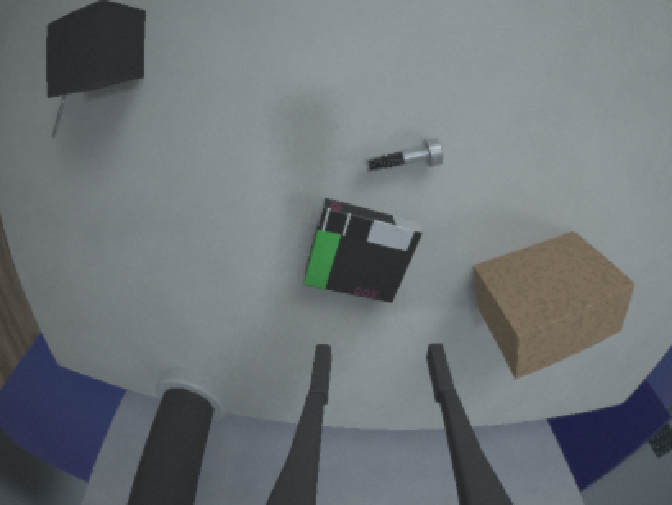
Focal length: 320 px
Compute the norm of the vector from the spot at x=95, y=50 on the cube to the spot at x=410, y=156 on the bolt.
21.2 cm

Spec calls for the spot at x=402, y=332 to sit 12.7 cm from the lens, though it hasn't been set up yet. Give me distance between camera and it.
29.1 cm

